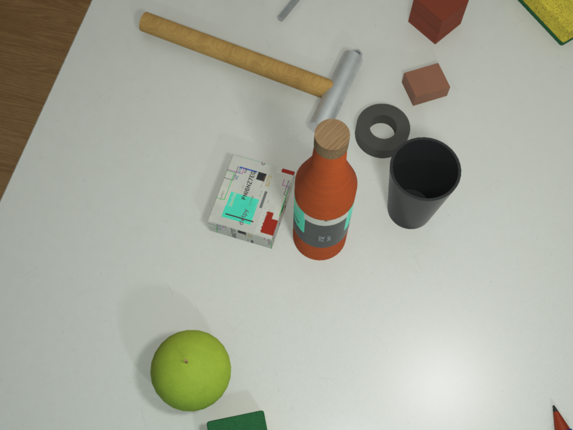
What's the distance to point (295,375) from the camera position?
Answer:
773 millimetres
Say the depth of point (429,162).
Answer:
799 millimetres
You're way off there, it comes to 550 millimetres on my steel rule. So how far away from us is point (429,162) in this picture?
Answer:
550 millimetres
